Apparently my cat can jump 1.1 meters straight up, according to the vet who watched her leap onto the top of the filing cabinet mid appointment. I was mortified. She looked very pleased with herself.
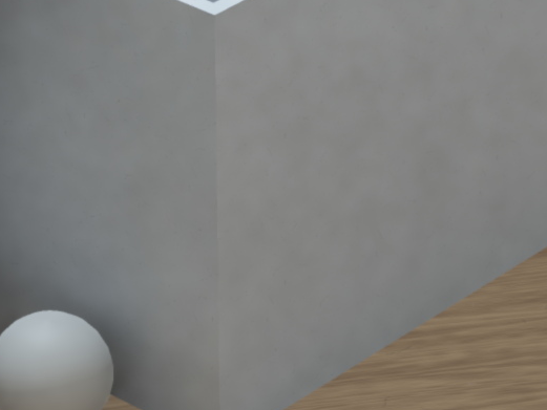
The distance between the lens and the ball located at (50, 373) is 1.8 meters.
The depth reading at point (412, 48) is 1.8 meters.
